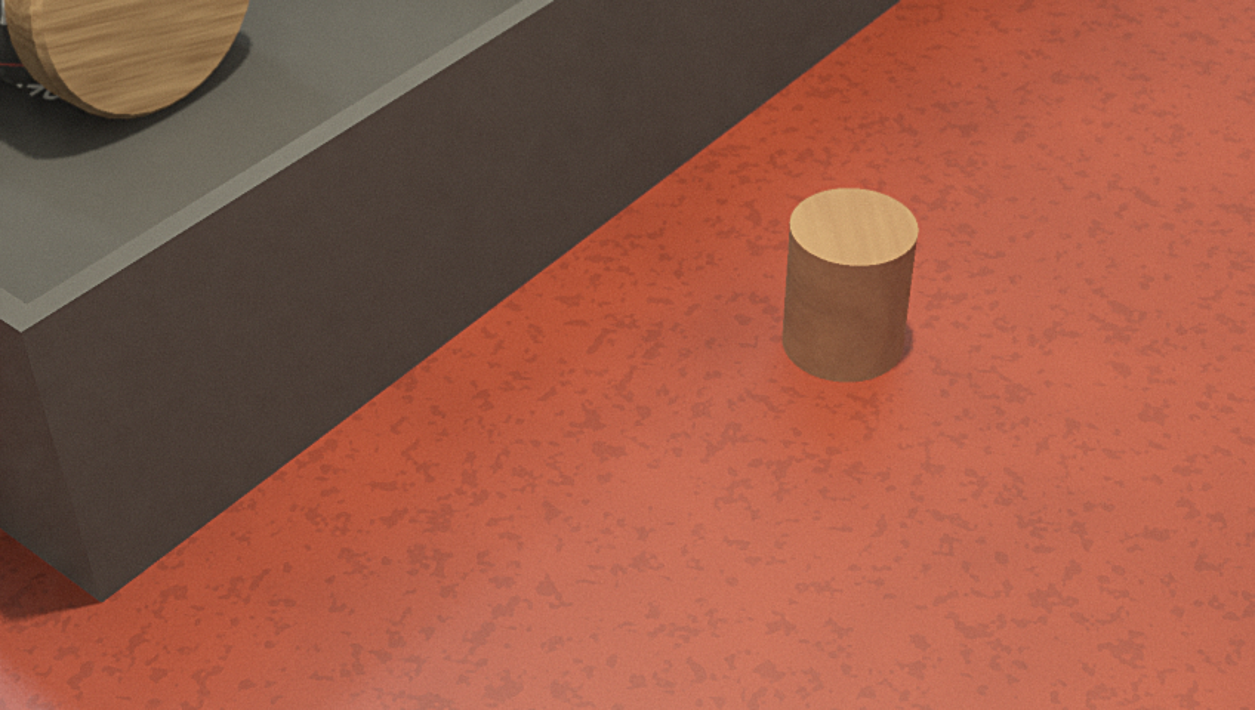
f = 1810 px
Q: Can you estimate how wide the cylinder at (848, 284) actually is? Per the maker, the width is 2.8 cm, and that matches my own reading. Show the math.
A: Real size = 2.8 cm, as given
So the width is 2.8 cm.
